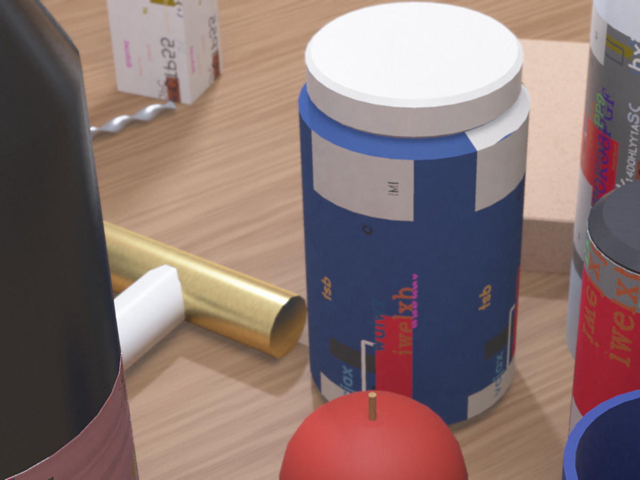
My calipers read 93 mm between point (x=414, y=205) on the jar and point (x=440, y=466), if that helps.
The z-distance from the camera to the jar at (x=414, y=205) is 526 mm.
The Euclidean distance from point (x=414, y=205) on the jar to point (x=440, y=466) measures 93 mm.
